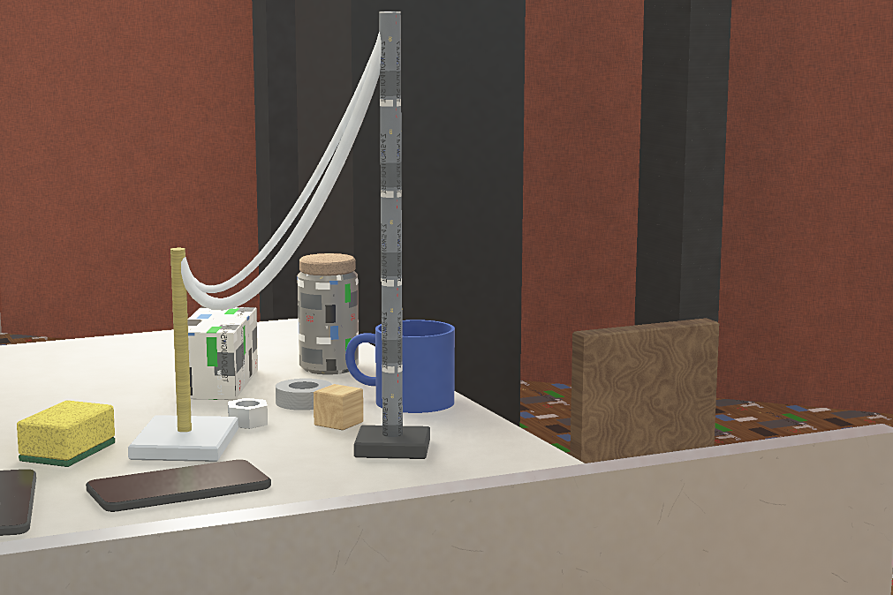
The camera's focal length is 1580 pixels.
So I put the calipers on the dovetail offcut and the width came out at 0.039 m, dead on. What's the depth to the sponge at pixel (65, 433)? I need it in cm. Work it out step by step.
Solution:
Real size ≈ 9.5 cm
Edge pixels: (18, 435), (114, 431)
Size in pixels = √((114 - 18)² + (435 - 431)²) = 96 px
Distance = focal length × real size / size in pixels = 1580 × 9.5 / 96 = 156.4 cm
